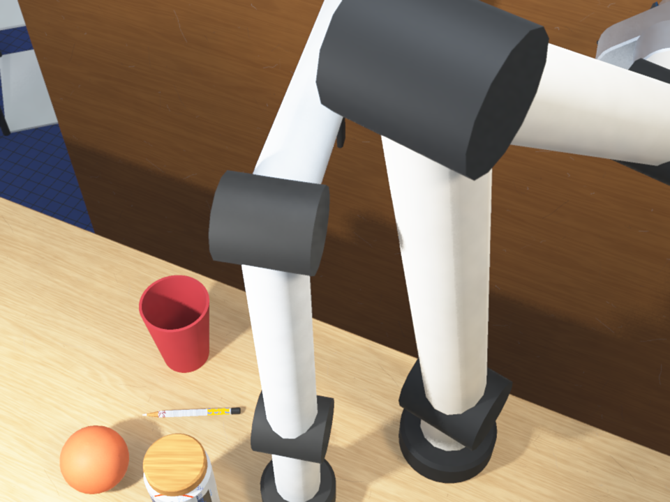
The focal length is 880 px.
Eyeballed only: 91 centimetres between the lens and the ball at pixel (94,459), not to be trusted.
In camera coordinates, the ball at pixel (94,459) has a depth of 84 centimetres.
